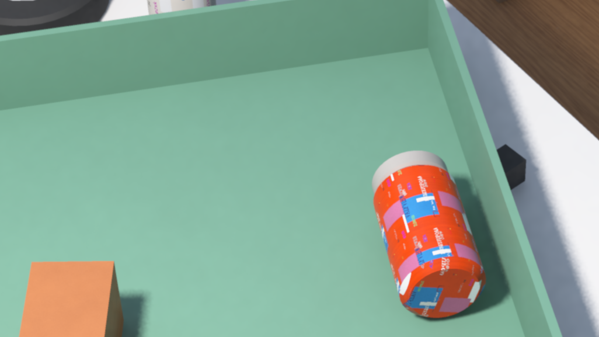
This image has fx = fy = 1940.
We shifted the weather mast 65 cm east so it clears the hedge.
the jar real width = 6 cm
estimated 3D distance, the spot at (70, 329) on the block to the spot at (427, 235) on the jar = 26 cm
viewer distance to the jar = 137 cm
